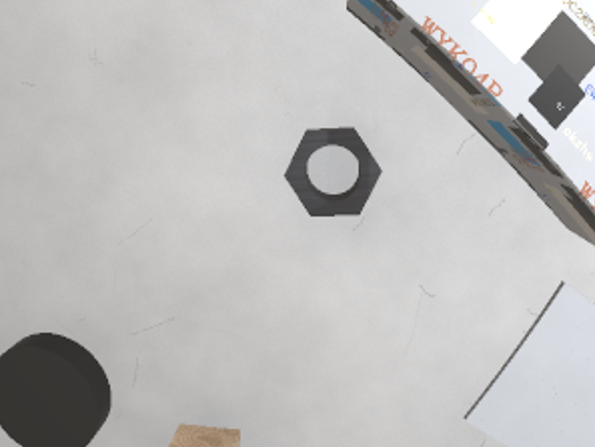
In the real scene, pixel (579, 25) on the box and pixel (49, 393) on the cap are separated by 255 millimetres, point to point.
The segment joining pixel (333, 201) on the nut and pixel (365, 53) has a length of 60 millimetres.
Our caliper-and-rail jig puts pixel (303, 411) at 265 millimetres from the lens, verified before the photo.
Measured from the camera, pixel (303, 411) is 265 millimetres away.
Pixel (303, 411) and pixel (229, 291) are 65 millimetres apart.
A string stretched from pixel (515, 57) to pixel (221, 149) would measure 127 millimetres.
